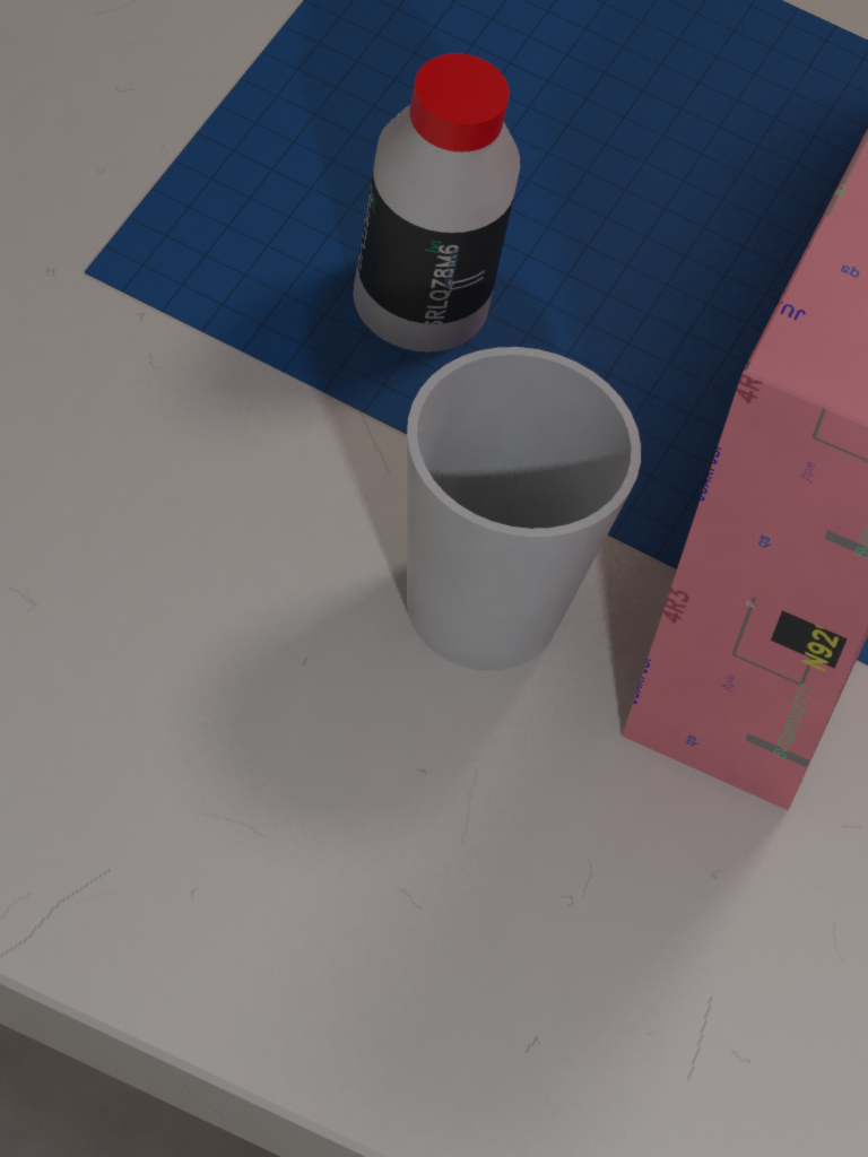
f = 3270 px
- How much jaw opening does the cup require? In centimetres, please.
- Roughly 6.6 centimeters.
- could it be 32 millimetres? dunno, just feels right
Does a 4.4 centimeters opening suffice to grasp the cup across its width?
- No.
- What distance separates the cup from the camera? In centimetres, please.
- Roughly 102.9 centimeters.
